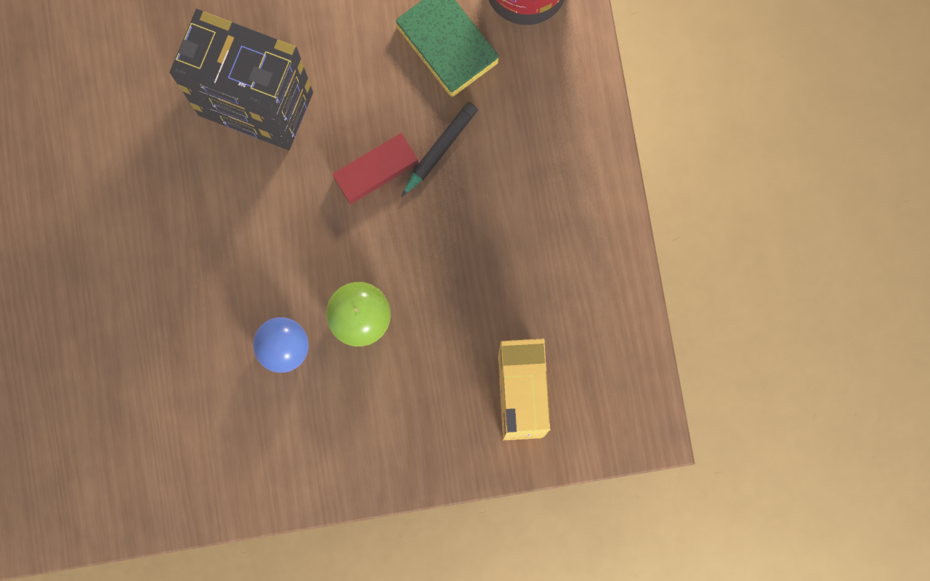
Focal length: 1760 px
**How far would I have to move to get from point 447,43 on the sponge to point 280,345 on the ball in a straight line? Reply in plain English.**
Looks like 1.2ft.

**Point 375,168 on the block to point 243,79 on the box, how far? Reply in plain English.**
0.7ft or so.

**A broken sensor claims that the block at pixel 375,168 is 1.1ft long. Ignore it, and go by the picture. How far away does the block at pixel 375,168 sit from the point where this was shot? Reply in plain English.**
The depth is 6ft.

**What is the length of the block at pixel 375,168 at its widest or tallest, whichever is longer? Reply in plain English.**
Probably 0.3ft.

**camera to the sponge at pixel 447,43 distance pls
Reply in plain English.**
Somewhere near 6.1ft.

